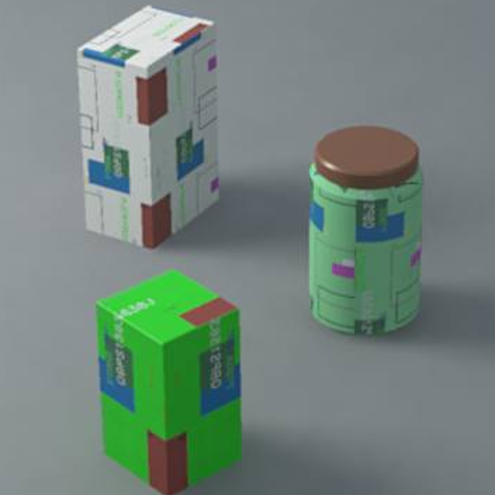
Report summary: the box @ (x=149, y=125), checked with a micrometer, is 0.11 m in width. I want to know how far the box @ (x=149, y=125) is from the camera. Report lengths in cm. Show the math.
True size = 11.0 cm (from the question)
Edge pixels: (82, 129), (217, 126)
Size in the image = sqrt((217 - 82)^2 + (129 - 126)^2) = 135 px
Focal length ≈ 2140 px
Distance = focal length * true size / size in the image = 2140 * 11.0 / 135 = 174.4 cm
